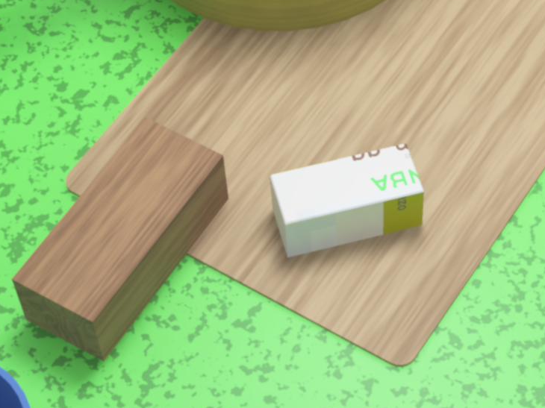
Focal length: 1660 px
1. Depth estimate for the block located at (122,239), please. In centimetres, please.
Roughly 84.2 cm from the viewpoint.
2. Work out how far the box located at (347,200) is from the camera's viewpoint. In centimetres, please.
Close to 86.8 cm.
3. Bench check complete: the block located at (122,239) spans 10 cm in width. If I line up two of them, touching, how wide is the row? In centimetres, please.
That would be 20 cm.
